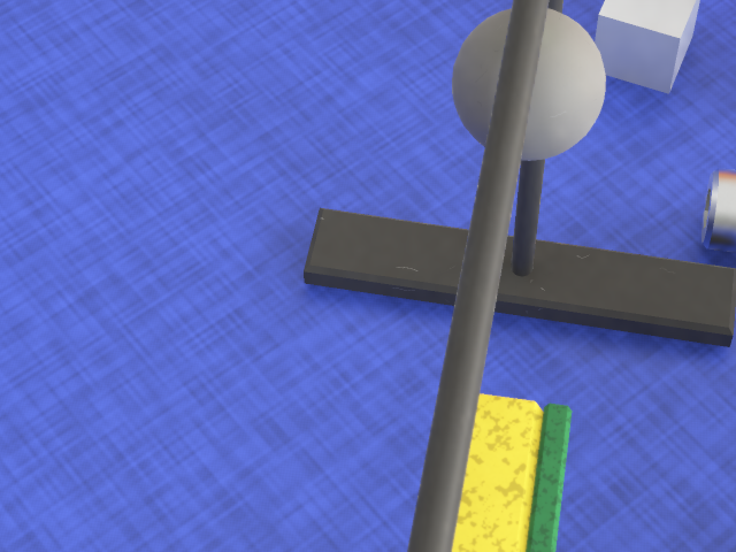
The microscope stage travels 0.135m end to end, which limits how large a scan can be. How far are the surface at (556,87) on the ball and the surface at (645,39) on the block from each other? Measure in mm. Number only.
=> 266
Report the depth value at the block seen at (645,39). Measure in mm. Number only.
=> 679
